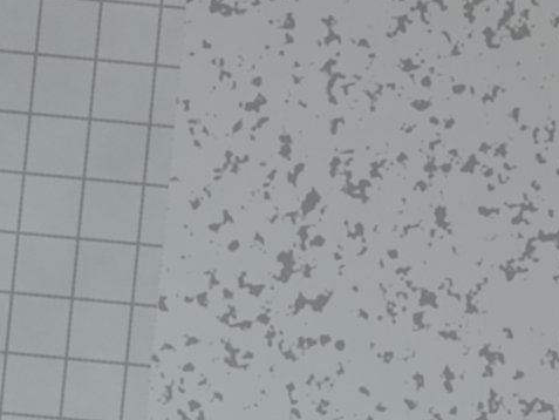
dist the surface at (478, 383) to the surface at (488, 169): 0.3 ft
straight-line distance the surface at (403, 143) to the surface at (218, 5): 0.3 ft
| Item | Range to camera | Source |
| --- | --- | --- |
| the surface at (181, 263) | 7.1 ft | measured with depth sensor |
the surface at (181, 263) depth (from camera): 7.1 ft
